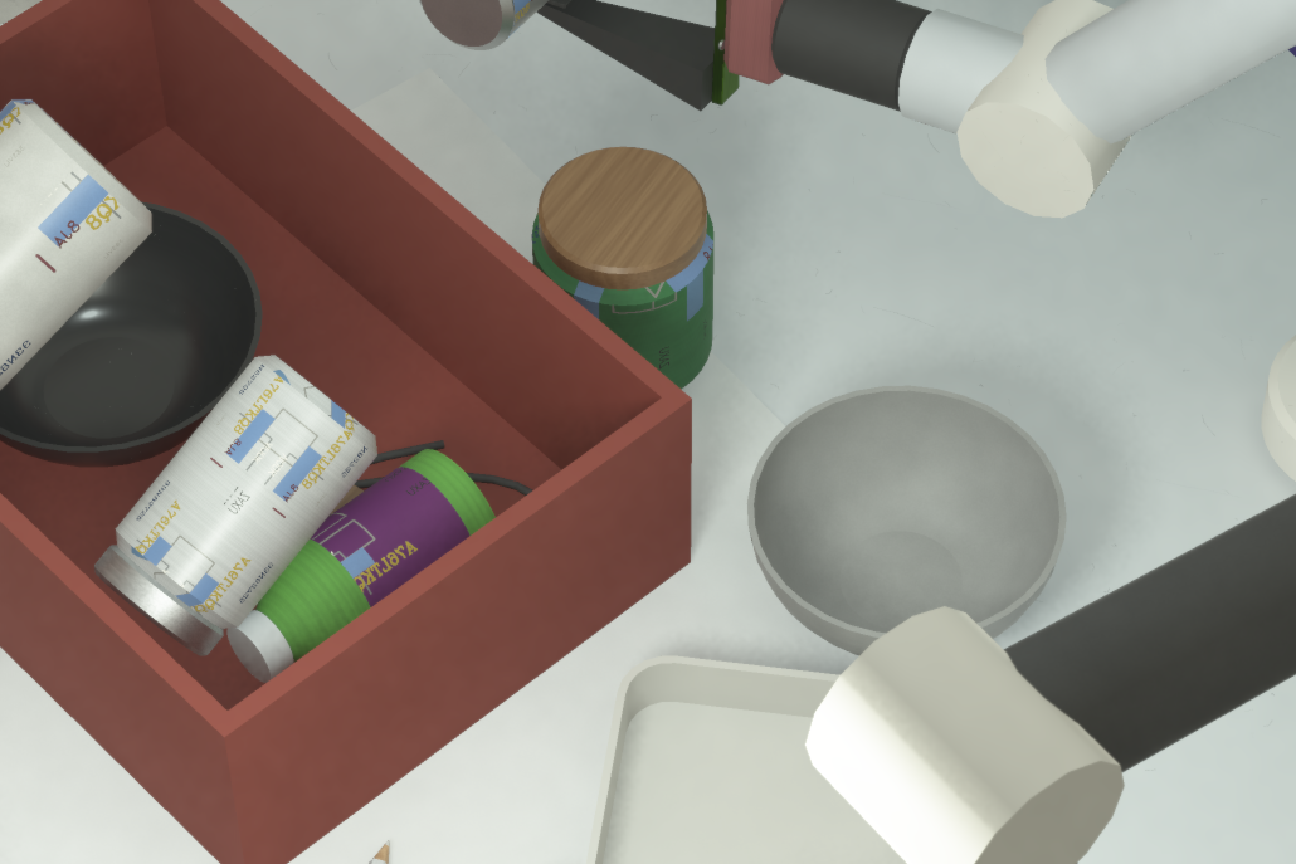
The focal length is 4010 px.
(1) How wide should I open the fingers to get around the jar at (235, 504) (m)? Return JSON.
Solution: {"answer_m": 0.07}
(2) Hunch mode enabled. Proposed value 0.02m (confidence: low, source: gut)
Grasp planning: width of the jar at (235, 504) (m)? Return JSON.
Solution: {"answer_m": 0.07}
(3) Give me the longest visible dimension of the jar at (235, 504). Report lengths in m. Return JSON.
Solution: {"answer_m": 0.12}
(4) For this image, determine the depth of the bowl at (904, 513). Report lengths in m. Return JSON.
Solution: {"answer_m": 1.85}
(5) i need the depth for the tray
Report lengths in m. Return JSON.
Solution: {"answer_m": 1.75}
